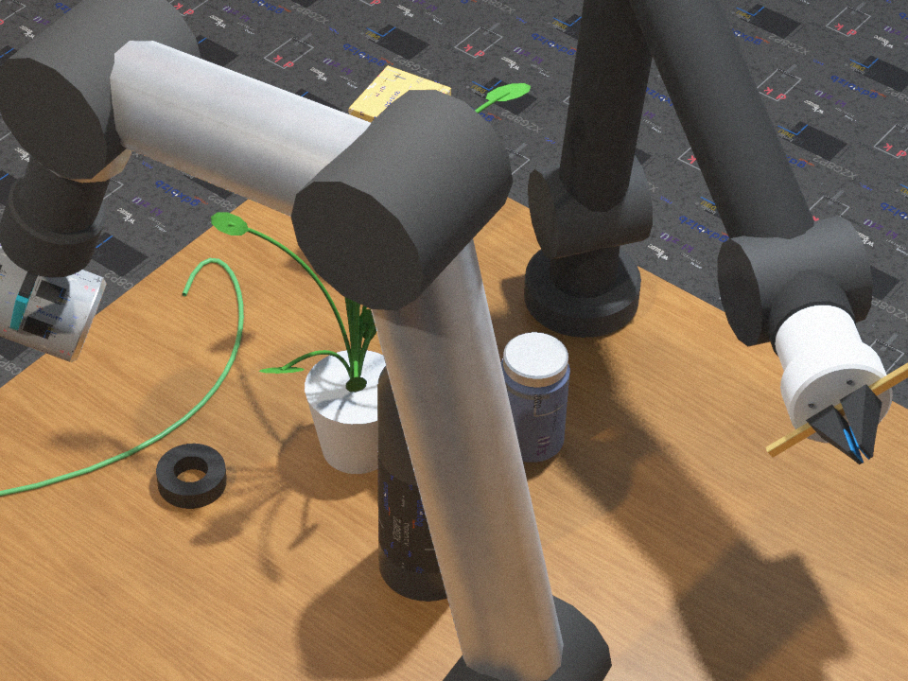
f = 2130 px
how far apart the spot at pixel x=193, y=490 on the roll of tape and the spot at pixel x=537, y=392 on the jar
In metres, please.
Roughly 0.33 metres.
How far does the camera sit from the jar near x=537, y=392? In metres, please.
Roughly 1.94 metres.
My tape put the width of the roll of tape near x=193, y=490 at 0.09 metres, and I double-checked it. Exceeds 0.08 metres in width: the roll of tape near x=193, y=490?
Yes.
